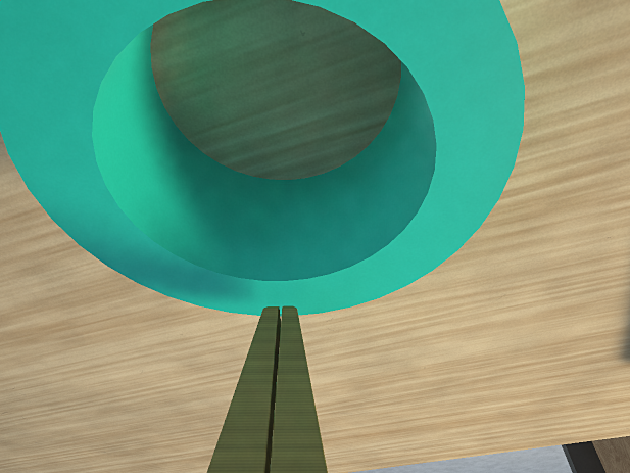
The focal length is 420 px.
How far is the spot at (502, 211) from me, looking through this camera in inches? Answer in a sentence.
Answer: The camera is 6.8 in from the spot at (502, 211).
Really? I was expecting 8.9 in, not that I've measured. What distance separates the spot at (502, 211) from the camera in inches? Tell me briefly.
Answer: Maybe 6.8 in.
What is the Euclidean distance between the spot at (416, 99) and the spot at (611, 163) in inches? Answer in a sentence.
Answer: They're about 3.7 in apart.
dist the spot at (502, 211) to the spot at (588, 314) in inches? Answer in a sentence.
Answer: It comes to 4 in.
